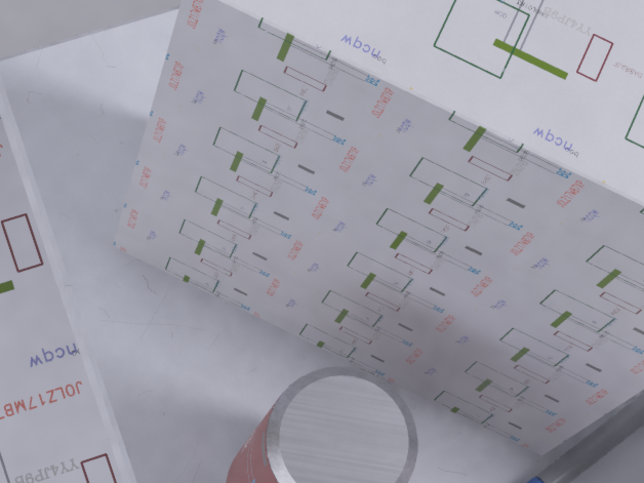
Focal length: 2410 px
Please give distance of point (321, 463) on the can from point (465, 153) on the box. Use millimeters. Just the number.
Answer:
167
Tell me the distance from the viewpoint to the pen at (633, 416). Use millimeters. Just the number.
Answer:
977
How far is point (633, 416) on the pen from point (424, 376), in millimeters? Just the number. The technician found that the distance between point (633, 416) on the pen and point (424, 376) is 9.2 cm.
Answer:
92
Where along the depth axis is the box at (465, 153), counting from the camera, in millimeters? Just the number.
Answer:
701
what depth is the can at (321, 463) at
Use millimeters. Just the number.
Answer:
827
